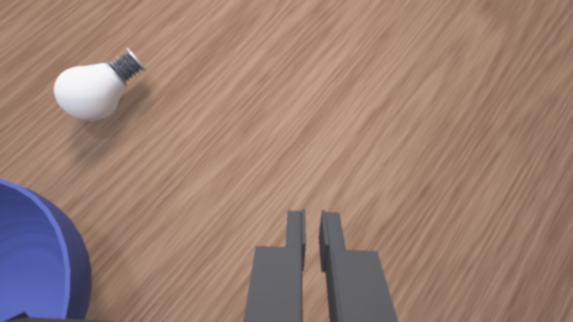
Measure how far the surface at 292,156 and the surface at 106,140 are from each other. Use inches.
7.3 inches
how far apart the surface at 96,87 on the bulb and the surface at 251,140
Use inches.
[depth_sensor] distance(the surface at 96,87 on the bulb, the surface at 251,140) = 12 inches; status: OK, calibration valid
12 inches
